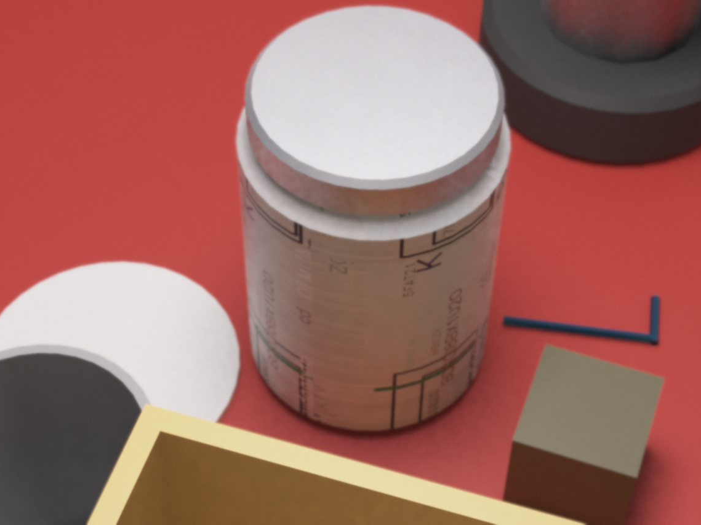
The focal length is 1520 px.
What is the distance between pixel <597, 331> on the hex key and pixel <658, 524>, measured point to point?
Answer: My estimate is 7.7 cm.
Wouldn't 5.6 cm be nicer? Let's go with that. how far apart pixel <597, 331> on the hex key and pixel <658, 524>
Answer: 7.7 cm or so.
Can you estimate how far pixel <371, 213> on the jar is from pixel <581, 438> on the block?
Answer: Close to 10.3 cm.
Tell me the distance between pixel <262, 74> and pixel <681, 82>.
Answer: Roughly 19.9 cm in a straight line.
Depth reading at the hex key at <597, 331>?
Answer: It's about 54 cm away.
